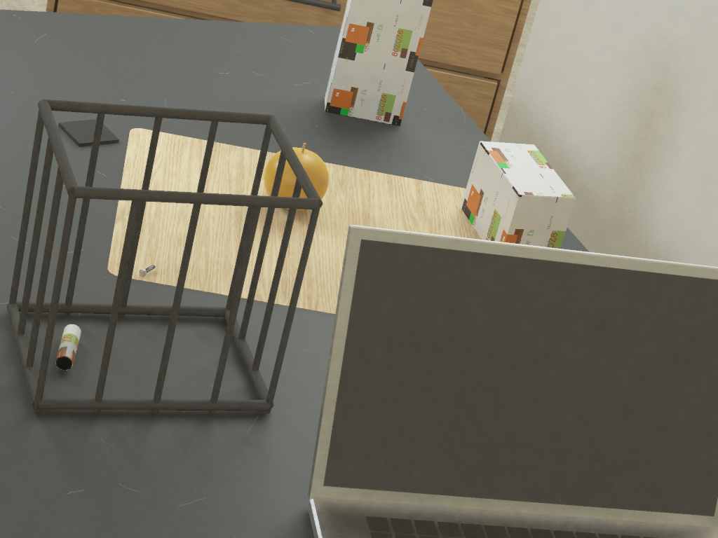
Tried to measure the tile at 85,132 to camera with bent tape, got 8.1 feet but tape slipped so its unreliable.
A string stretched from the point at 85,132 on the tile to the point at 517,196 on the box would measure 1.4 feet.
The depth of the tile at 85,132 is 6.2 feet.
